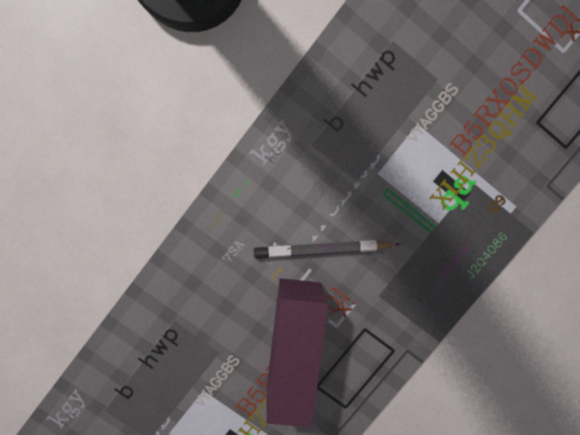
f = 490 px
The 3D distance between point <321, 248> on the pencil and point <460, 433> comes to 8.8 inches.
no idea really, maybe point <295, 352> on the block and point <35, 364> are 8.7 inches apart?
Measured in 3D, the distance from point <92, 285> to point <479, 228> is 13.1 inches.
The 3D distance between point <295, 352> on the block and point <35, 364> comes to 9.2 inches.
